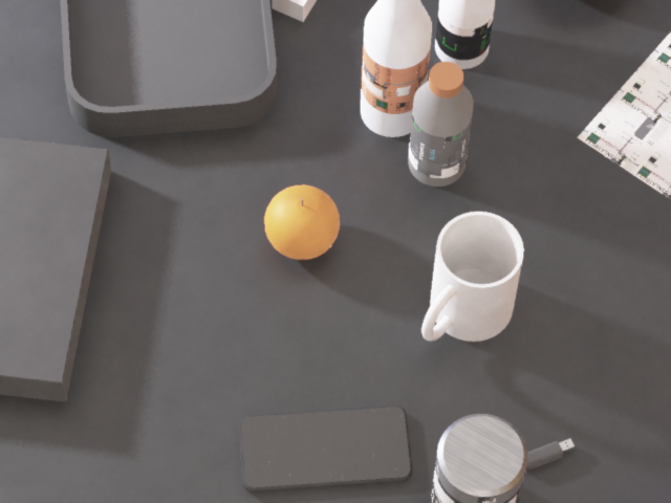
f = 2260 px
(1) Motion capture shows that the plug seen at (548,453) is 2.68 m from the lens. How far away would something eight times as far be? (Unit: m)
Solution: 21.44 m
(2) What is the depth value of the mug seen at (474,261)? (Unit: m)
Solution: 2.79 m
